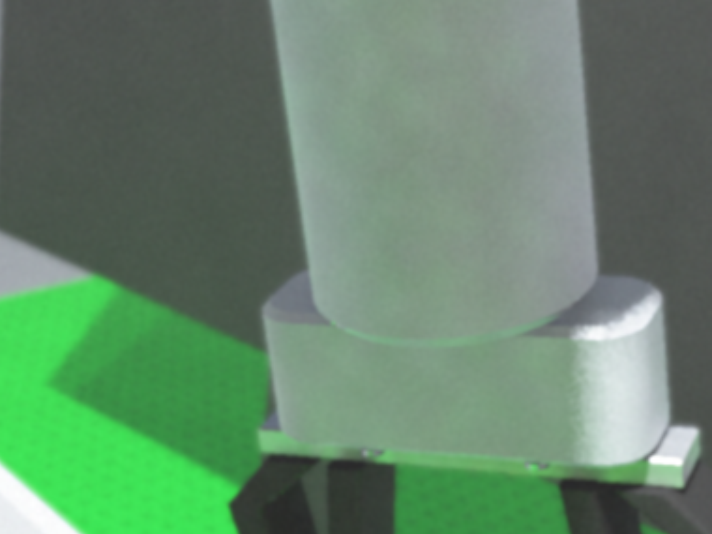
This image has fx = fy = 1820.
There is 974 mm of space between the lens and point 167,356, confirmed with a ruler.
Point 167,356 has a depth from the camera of 974 mm.
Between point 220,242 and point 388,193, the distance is 447 mm.
